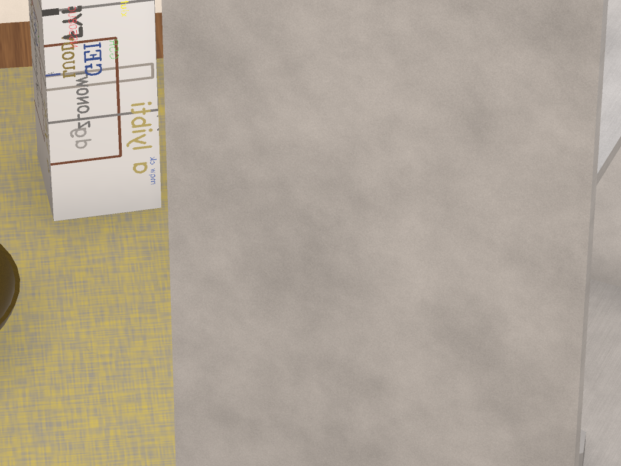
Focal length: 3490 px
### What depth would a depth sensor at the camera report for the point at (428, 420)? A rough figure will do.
190 centimetres.

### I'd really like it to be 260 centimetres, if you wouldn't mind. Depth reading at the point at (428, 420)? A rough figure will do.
190 centimetres.

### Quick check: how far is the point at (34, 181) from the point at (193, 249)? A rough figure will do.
40 centimetres.

